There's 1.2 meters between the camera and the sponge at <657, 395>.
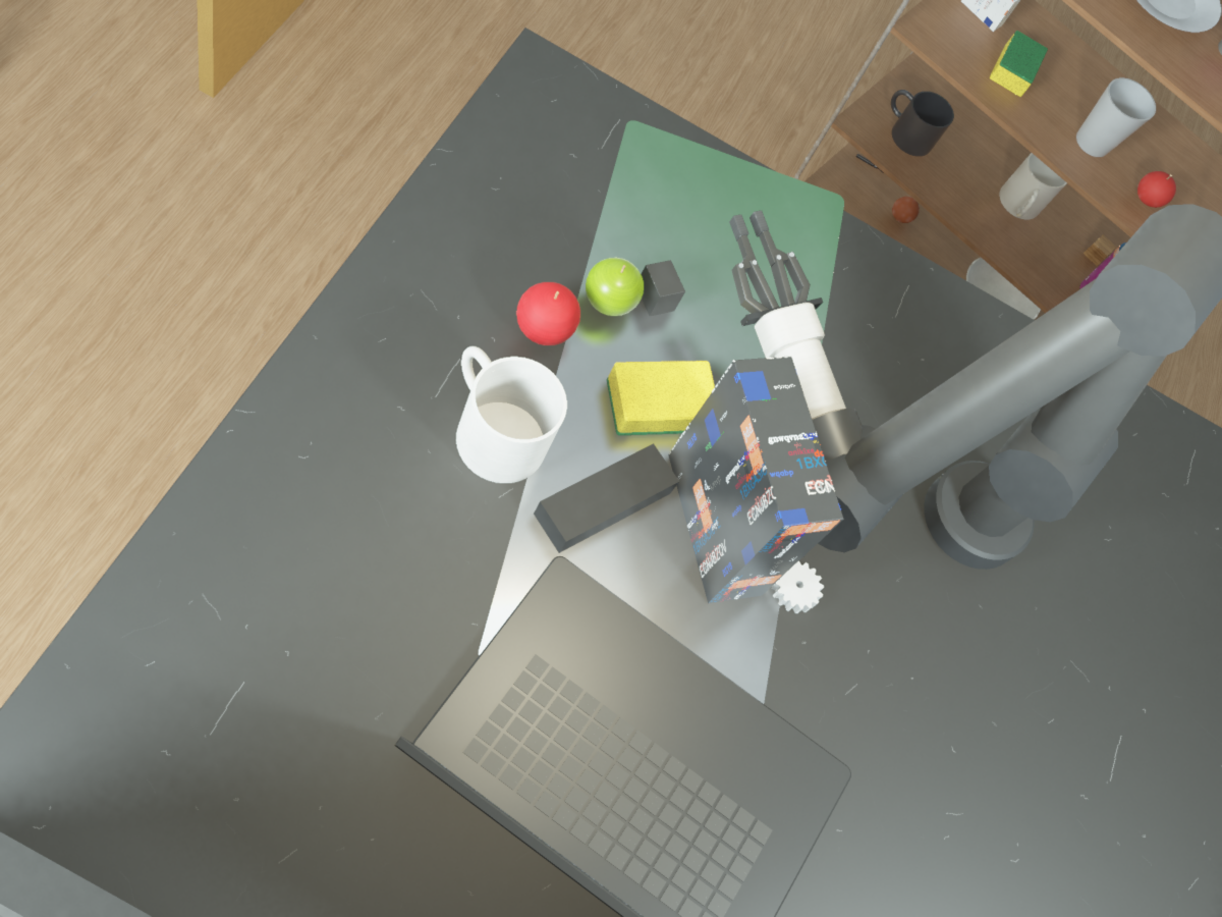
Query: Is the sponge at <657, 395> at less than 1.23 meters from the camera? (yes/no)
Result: yes
